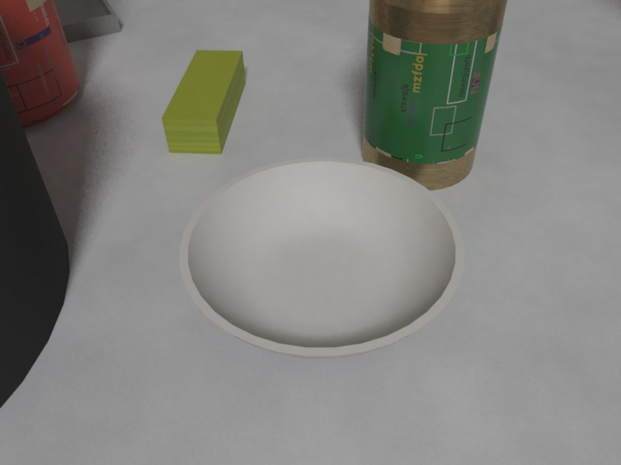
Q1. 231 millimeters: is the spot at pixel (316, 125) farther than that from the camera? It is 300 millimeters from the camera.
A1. Yes

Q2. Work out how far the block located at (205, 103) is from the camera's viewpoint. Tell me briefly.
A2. 280 millimeters.

